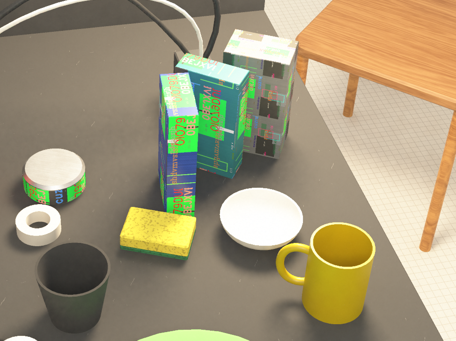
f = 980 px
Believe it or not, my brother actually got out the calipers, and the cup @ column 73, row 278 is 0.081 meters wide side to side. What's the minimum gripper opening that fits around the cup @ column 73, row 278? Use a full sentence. The width of the cup @ column 73, row 278 is 0.081 meters.
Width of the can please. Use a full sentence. The width of the can is 0.084 meters.
